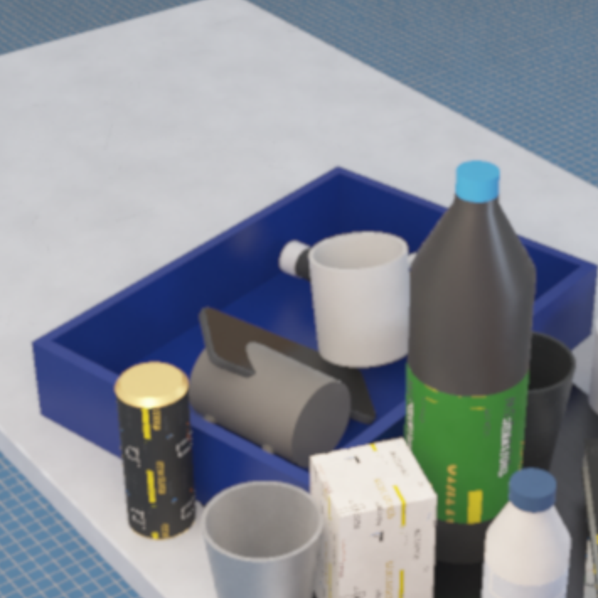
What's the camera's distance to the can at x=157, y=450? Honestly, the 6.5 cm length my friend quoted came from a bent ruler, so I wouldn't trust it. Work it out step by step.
Real size ≈ 14.0 cm
Edge pixels: (150, 364), (163, 540)
Apparent size = sqrt((163 - 150)^2 + (540 - 364)^2) = 176 px
Focal length ≈ 1610 px
Depth = focal length * real size / apparent size = 1610 * 14.0 / 176 = 128.1 cm
